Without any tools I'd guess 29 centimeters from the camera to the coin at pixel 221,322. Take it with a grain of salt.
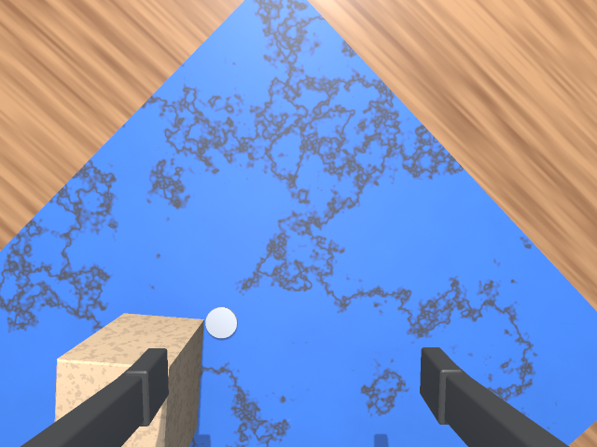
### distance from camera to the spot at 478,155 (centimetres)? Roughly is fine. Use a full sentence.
The spot at 478,155 has a depth from the camera of 21 centimeters.

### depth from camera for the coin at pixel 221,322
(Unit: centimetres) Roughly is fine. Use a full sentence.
The distance from the camera to the coin at pixel 221,322 is 21 centimeters.

